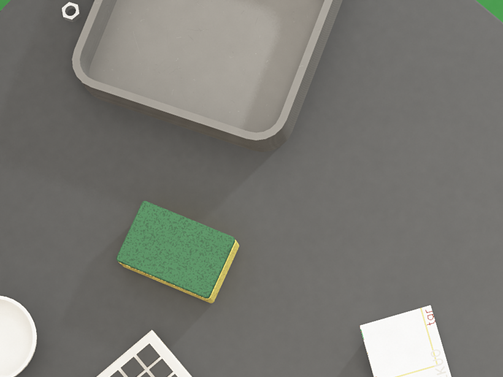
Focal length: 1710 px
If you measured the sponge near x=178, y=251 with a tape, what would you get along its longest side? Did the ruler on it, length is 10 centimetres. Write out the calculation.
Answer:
Real span: about 10.0 cm (from the question)
There's nothing to calculate: the length is 10.0 cm.
